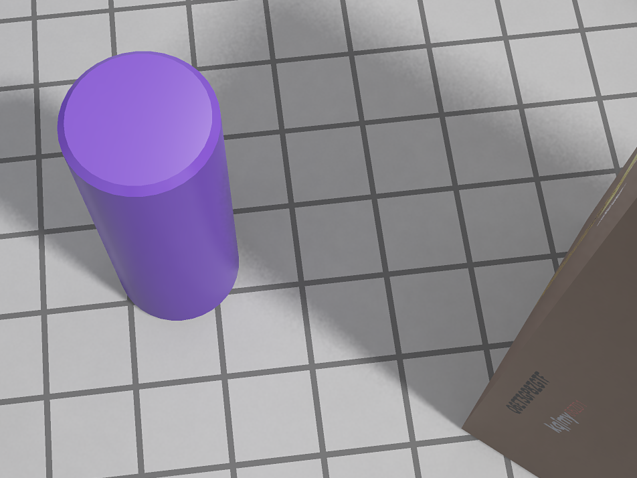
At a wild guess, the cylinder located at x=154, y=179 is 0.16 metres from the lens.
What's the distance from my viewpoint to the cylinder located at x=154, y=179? 0.186 metres
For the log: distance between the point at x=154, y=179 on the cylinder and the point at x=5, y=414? 0.092 metres
